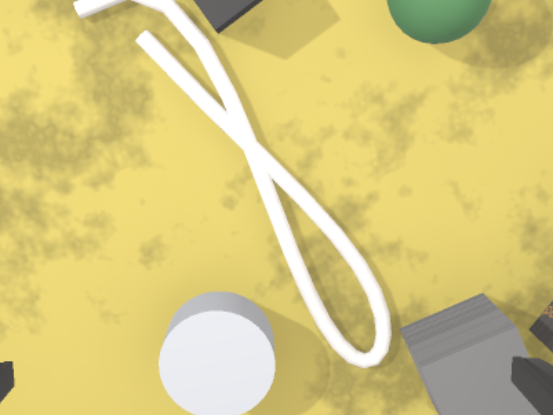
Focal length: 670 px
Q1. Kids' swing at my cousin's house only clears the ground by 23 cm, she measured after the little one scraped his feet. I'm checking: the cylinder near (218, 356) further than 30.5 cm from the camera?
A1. no

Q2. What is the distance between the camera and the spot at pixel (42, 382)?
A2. Approximately 25 cm.

